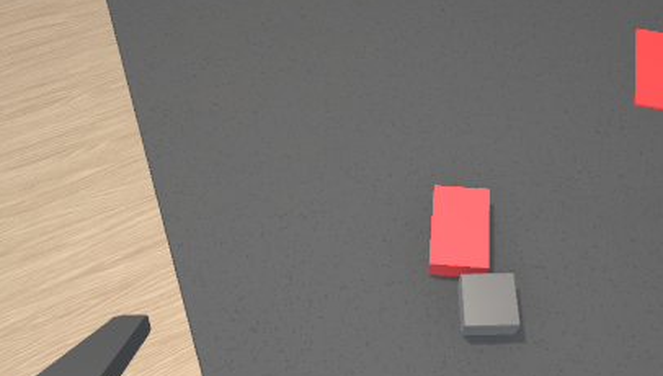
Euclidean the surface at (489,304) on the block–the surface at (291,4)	36 cm
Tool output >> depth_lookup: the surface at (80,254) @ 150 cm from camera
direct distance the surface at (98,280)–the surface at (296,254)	120.2 cm
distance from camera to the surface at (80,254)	150 cm
